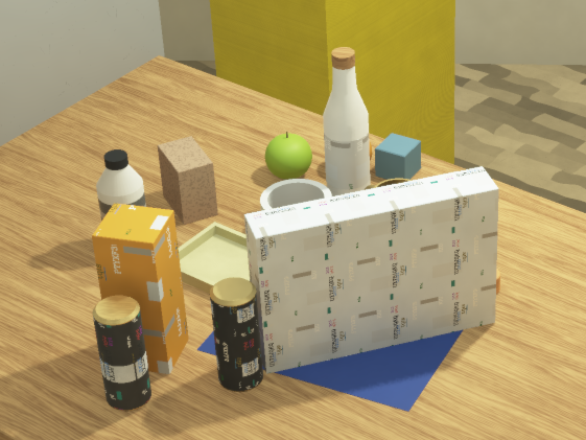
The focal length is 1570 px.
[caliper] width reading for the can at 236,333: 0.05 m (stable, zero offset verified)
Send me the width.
0.05 m
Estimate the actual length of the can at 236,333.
0.13 m
